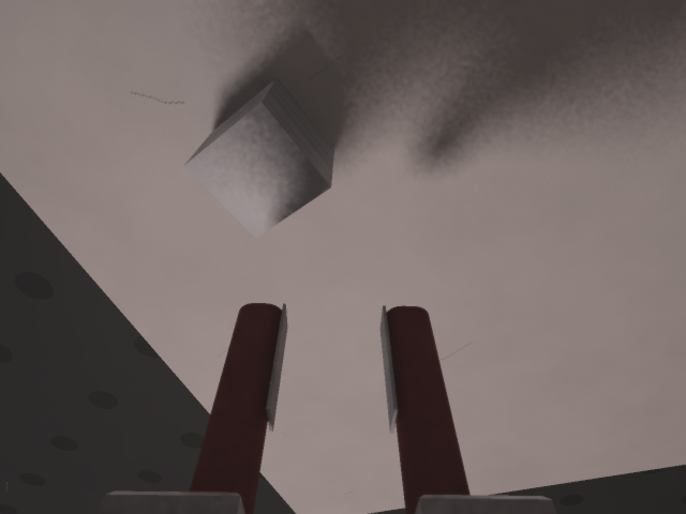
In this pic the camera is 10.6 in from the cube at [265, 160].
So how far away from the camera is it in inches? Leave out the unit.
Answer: 10.6
